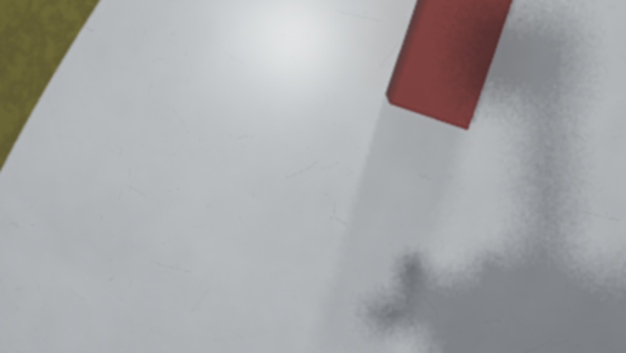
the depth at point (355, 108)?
About 31.4 cm.
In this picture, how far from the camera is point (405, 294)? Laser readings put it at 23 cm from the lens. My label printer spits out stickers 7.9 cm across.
Depth: 23 cm.
